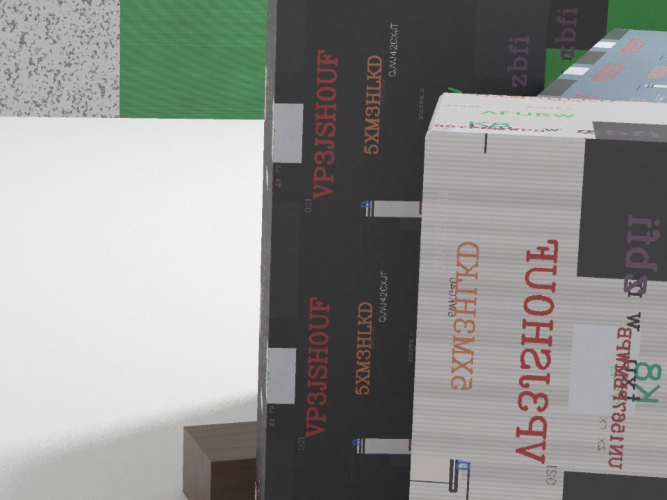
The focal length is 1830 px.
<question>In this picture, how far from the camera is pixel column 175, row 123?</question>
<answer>130.9 centimeters</answer>
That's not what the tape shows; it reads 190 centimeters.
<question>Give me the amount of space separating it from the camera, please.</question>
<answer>190 centimeters</answer>
